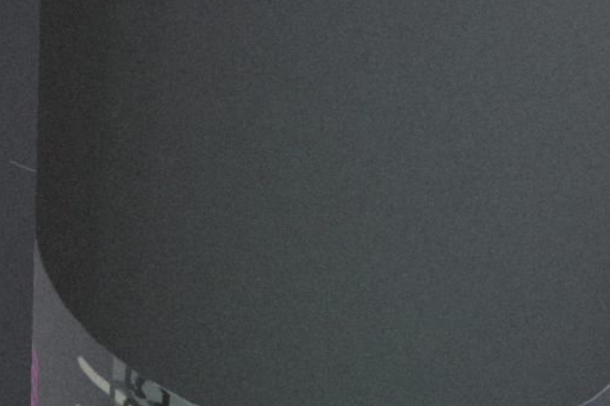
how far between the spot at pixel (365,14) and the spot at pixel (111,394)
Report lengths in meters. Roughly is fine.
0.07 metres
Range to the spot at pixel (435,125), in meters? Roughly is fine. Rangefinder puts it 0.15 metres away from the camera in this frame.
0.15 metres, going by the figure you gave.
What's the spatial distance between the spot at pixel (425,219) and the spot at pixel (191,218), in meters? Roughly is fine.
Straight line: 0.03 metres.
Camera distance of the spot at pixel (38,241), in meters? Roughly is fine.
0.2 metres from the camera.
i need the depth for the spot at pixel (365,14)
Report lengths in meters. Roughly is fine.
The depth is 0.14 metres.
